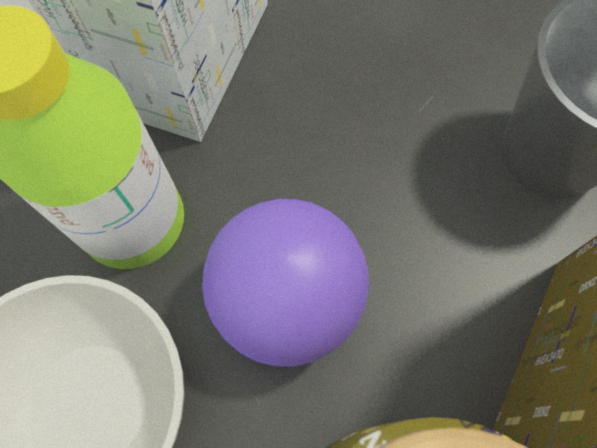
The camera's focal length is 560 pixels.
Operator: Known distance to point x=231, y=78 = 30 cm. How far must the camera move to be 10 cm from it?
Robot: 20 cm.
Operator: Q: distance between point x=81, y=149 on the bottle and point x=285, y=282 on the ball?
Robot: Roughly 8 cm.
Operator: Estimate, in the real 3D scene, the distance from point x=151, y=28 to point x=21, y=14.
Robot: Roughly 5.8 cm.
